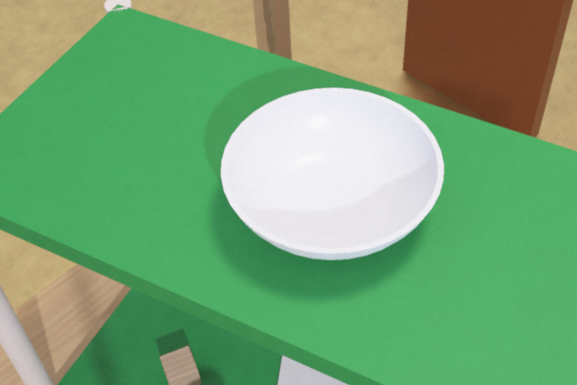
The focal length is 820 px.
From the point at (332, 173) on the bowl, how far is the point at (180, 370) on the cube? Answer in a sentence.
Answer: The vector from the point at (332, 173) on the bowl to the point at (180, 370) on the cube has a length of 27.9 centimetres.
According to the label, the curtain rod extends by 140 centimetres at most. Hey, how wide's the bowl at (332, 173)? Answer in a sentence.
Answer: The physical width of the bowl at (332, 173) comes out to 11.7 centimetres.
